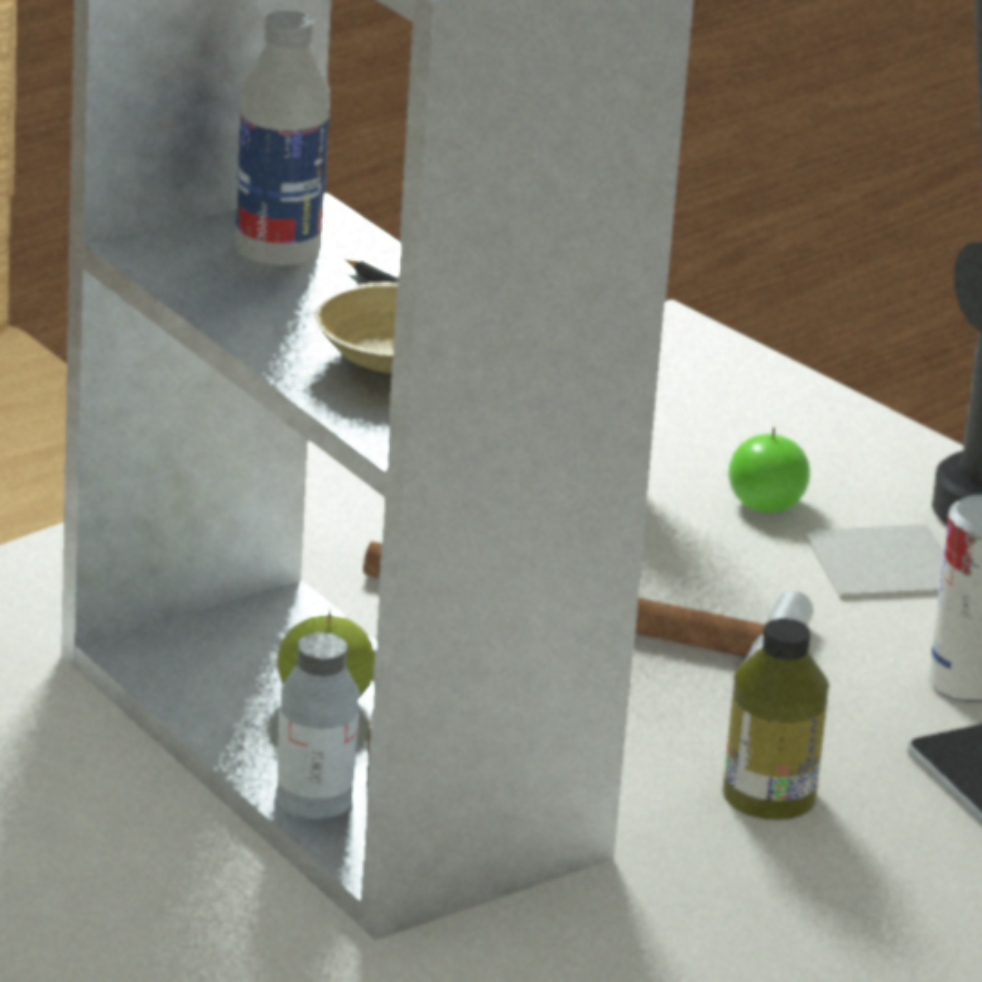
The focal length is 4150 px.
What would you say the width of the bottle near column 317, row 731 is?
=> approximately 5cm
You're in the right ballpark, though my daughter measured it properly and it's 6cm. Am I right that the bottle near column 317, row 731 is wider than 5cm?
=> yes
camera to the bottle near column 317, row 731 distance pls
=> approximately 327cm
